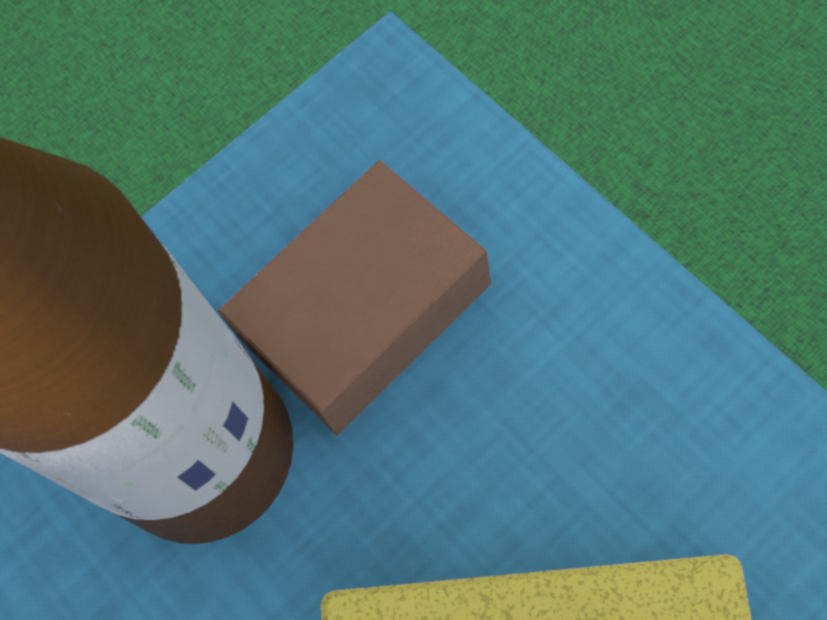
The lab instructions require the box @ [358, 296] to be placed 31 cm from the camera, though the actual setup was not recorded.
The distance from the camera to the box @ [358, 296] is 34.4 cm.
